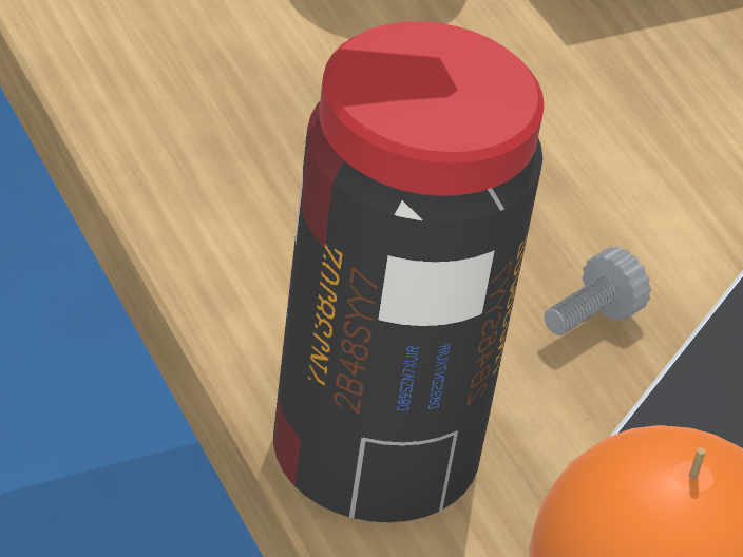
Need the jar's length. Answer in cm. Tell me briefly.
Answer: Around 15.2 centimetres, longest side.
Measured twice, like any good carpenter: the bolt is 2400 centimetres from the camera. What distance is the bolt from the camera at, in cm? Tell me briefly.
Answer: I think there's been a mix-up: it looks like 75.4 centimetres, not 2400 centimetres.
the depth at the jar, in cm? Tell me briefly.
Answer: I'd say 60.6 centimetres.
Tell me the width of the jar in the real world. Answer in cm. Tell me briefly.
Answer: Somewhere near 6.4 centimetres.
